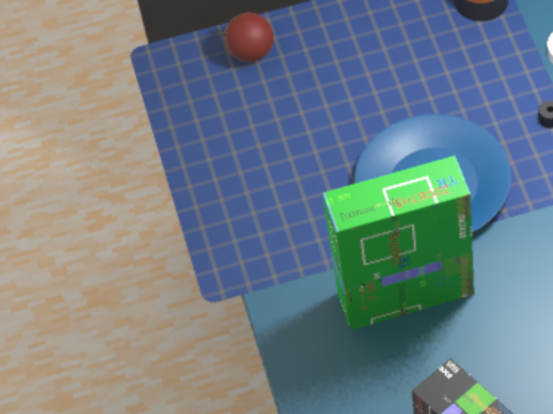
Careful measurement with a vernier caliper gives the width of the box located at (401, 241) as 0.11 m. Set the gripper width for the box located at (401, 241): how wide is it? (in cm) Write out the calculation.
Actual size = 11.0 cm (from the question)
Answer: 11.0 cm
